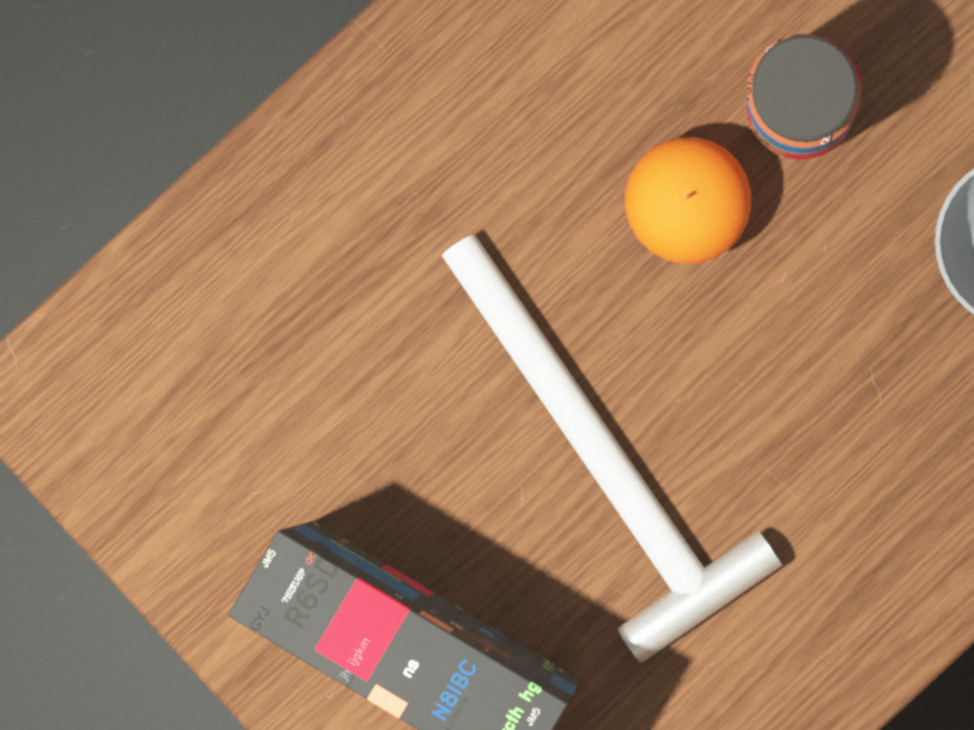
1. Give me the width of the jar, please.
The jar measures 0.07 m across.
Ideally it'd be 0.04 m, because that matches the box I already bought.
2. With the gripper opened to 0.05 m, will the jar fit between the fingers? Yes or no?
no
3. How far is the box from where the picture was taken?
Seen from the camera, the box lies at a depth of 1.98 m.
